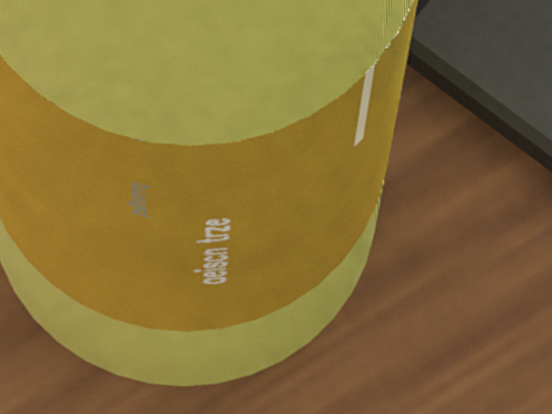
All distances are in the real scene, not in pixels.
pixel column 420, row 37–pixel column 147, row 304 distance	9.6 cm
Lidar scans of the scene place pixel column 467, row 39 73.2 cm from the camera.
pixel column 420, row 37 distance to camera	73.2 cm
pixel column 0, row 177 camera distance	66.3 cm
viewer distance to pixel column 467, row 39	73.2 cm
